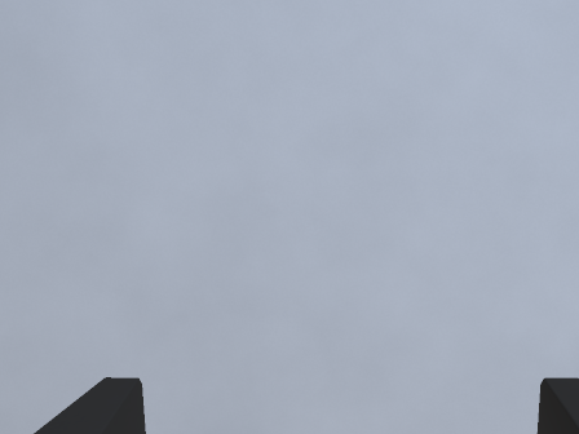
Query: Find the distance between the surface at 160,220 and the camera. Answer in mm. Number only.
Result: 265
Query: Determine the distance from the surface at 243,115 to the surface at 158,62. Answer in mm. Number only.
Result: 39
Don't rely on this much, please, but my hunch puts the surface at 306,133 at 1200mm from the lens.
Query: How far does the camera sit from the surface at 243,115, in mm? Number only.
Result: 252
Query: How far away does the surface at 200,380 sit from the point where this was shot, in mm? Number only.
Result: 278
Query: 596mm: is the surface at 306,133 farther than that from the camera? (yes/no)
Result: no
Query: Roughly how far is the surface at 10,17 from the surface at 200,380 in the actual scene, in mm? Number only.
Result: 168
